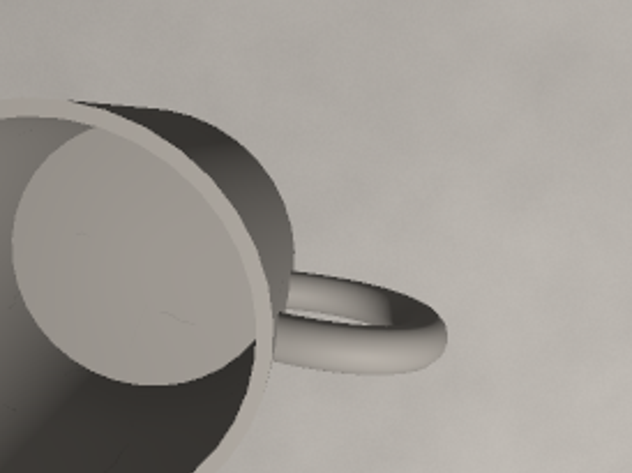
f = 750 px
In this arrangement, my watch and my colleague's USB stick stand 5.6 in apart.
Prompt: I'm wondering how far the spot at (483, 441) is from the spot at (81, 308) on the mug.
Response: 4.7 in

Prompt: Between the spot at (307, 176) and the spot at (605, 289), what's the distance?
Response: 3.5 in

